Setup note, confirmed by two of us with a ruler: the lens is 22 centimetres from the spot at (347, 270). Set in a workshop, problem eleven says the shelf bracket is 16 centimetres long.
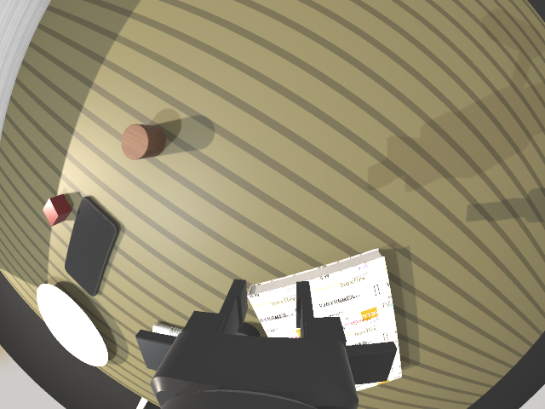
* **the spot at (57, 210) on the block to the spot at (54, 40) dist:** 22.5 centimetres
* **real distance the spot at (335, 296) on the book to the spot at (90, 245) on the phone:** 28.4 centimetres
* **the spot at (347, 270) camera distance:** 22 centimetres
